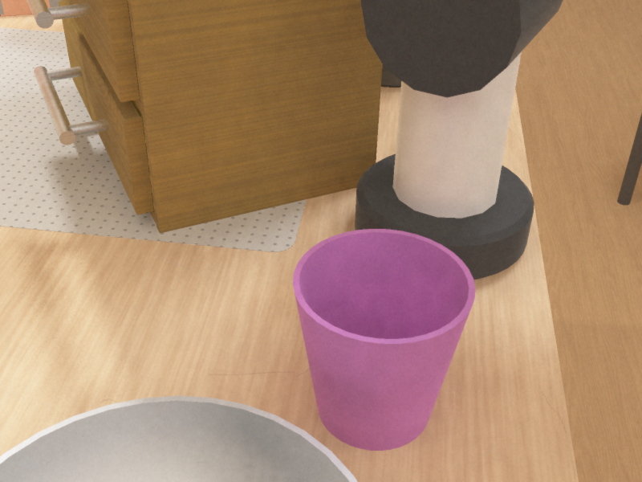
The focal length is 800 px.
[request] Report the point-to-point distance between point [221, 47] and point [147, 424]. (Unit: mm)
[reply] approx 238 millimeters
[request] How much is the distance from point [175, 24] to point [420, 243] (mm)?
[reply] My estimate is 198 millimeters.
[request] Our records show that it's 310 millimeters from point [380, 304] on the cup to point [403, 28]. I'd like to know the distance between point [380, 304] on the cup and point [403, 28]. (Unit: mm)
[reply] I get 310 millimeters.
